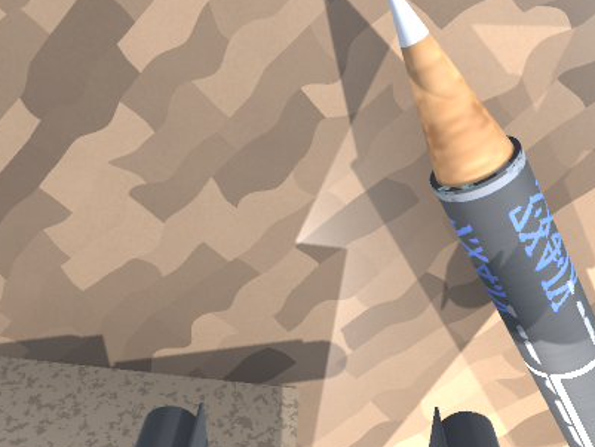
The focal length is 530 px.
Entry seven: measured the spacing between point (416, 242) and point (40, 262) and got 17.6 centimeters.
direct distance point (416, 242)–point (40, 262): 17.6 centimeters.
